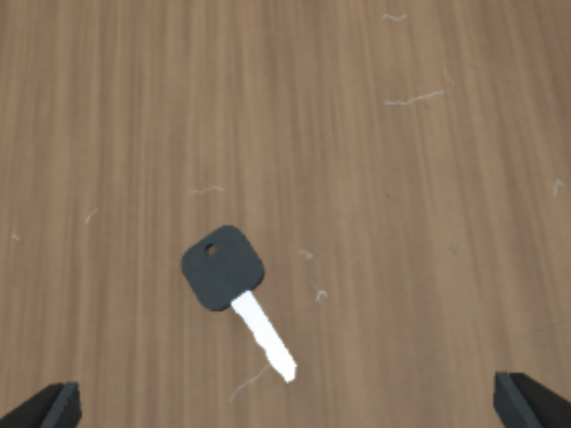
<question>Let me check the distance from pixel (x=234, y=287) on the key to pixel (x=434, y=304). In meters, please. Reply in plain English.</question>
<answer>I get 0.064 meters.</answer>
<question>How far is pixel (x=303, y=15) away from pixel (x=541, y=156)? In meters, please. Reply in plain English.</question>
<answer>It comes to 0.102 meters.</answer>
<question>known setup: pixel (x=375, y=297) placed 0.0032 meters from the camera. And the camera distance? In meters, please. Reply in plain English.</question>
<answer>Roughly 0.206 meters. The 0.0032 meters figure must have the wrong number or unit.</answer>
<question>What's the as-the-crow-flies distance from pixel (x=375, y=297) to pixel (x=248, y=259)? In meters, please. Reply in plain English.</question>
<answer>It comes to 0.043 meters.</answer>
